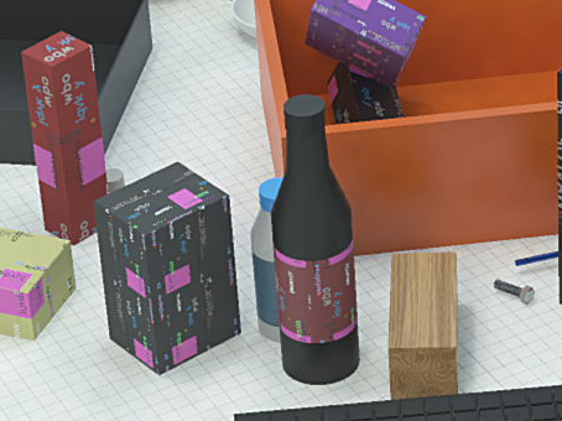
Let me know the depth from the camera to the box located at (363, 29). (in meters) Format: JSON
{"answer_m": 2.2}
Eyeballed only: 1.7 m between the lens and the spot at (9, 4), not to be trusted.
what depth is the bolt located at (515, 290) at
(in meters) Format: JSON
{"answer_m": 2.16}
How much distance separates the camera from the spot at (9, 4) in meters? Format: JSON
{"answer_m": 2.53}
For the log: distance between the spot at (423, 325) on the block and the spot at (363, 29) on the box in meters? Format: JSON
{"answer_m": 0.27}
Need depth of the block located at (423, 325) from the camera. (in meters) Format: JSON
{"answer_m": 2.06}
